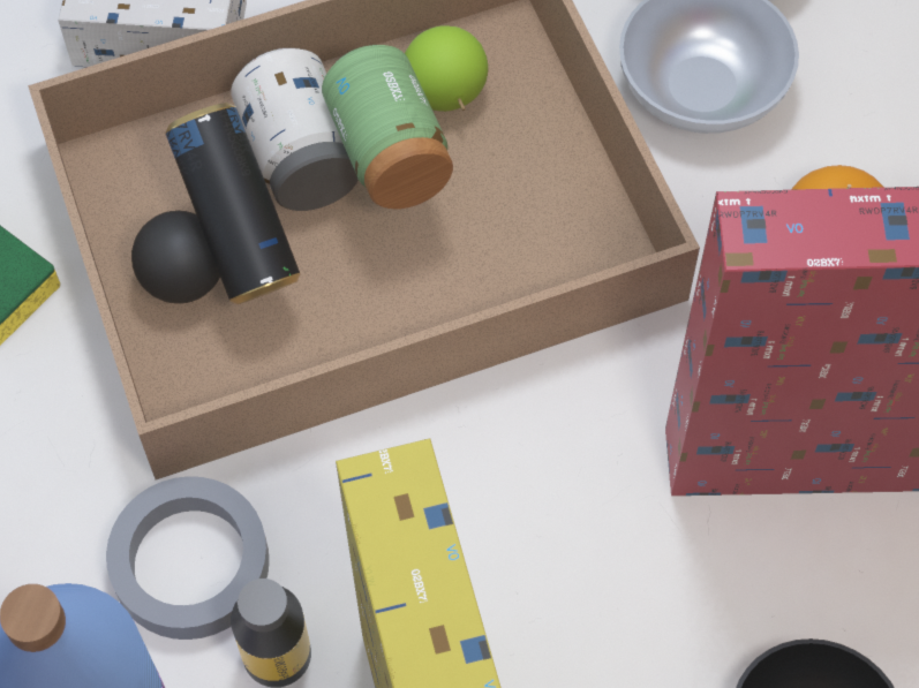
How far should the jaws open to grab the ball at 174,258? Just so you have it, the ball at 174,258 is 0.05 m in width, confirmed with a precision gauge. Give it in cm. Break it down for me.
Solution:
Actual size = 5.0 cm, as given
Answer: 5.0 cm
